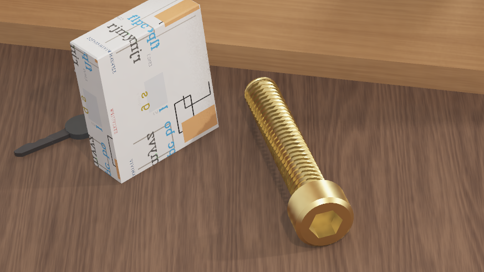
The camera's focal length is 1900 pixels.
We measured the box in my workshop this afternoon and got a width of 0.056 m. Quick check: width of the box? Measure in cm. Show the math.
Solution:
Physical size ≈ 5.6 cm (as stated)
So the width is 5.6 cm.
